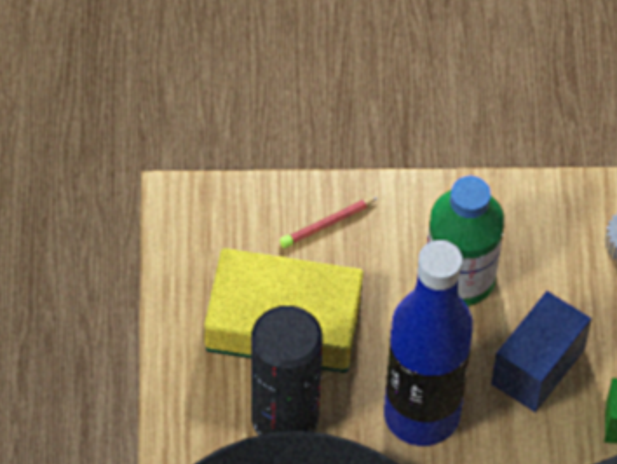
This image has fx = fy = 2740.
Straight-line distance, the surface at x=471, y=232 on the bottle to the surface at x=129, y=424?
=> Roughly 83 centimetres.
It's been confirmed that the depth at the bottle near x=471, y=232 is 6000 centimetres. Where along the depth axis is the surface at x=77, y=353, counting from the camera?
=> Its depth is about 288 centimetres.
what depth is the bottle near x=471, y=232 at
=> I think there's been a mix-up: it looks like 209 centimetres, not 6000 centimetres.
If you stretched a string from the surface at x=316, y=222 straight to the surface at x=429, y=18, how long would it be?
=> roughly 95 centimetres
